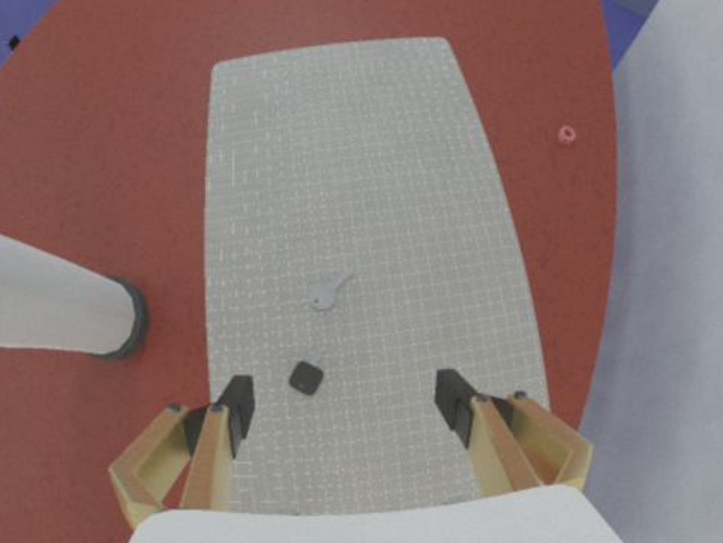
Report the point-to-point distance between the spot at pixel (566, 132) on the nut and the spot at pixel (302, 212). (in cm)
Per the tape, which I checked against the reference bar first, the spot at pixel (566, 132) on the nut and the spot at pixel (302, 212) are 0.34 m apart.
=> 34
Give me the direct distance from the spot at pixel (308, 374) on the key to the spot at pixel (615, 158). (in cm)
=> 45.4
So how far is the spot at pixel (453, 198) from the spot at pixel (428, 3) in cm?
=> 33.6
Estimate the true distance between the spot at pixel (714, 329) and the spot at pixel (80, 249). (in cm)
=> 82.7
